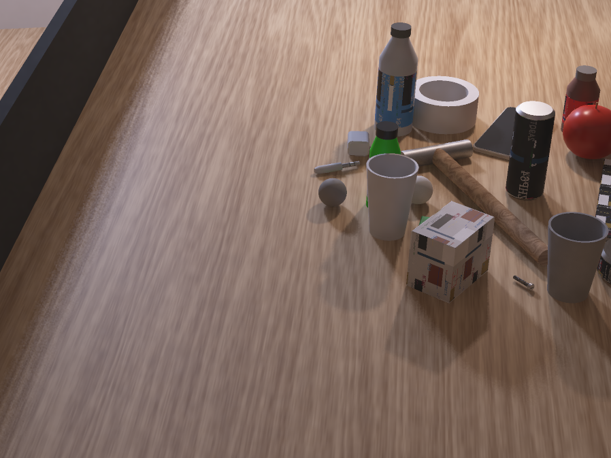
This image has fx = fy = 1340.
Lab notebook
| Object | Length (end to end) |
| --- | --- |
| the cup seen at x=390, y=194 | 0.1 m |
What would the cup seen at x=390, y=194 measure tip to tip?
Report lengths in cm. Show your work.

True span = 10.0 cm (your figure)
There's nothing to calculate: the length is 10.0 cm.
